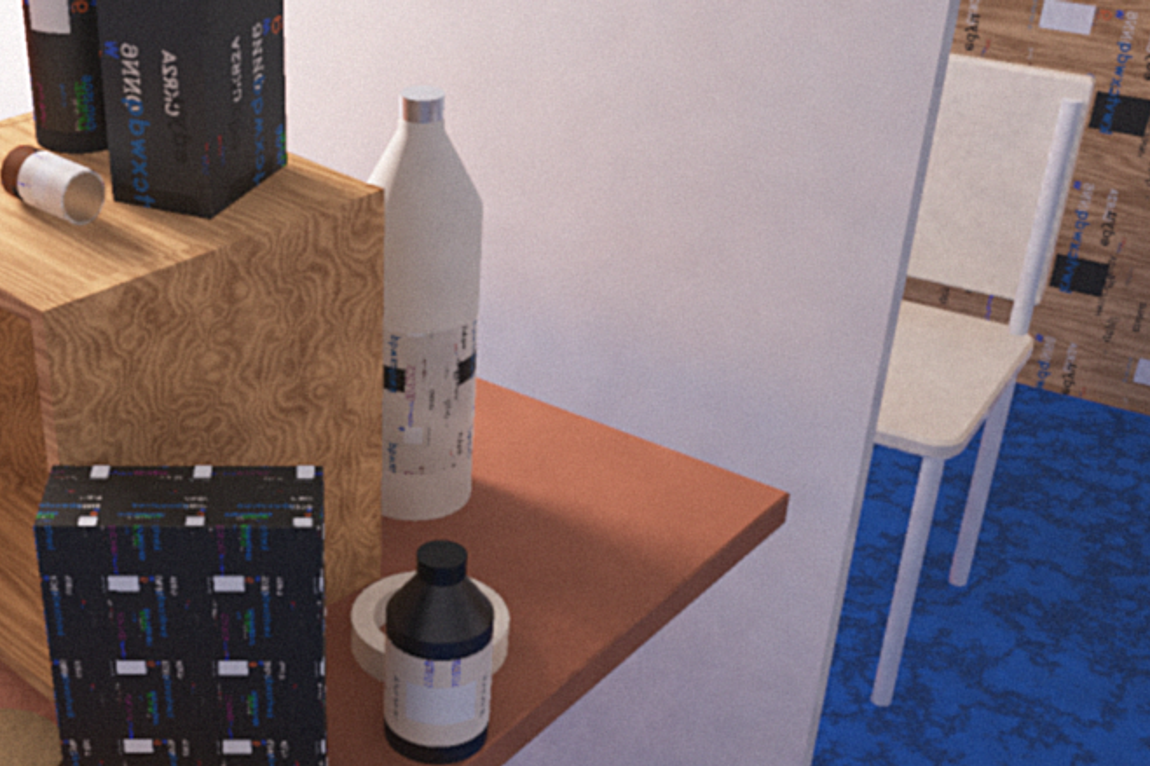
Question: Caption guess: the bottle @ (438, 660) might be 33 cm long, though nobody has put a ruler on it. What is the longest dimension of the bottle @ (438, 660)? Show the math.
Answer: Depth ~ 102.0 cm
Opposite edges: (435, 763), (442, 540)
Span in the image = sqrt((442 - 435)**2 + (763 - 540)**2) = 223 px
Focal length ~ 1700 px
Real span = depth * span in the image / focal length = 102.0 * 223 / 1700 = 13.4 cm
